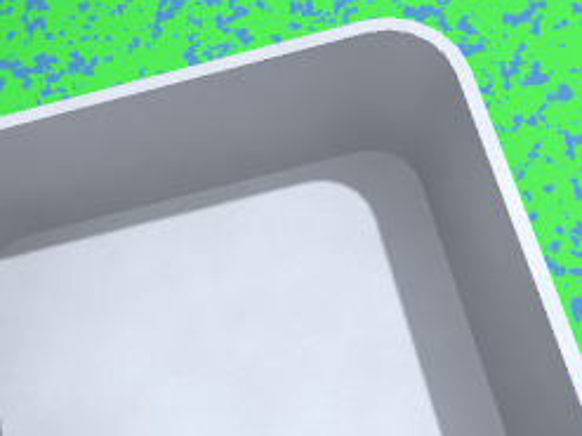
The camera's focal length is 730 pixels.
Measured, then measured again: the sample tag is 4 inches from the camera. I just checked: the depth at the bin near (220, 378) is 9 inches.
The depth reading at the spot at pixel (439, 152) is 8 inches.
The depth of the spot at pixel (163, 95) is 7 inches.
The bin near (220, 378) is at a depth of 9 inches.
